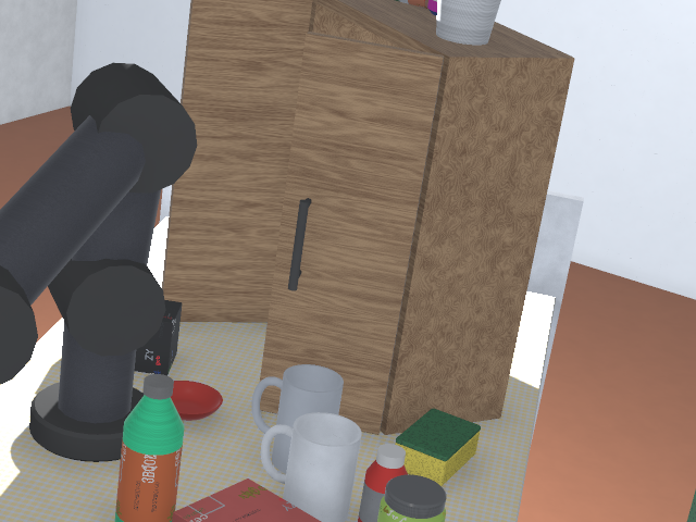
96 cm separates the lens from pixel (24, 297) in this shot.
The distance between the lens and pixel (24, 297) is 96 cm.
